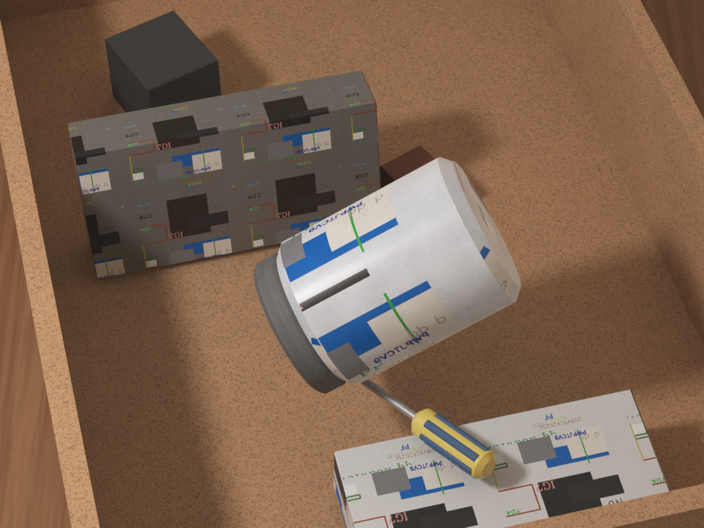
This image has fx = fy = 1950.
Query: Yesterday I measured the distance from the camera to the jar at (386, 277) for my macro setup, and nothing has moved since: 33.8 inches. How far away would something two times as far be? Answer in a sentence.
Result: That comes to 67.6 inches.
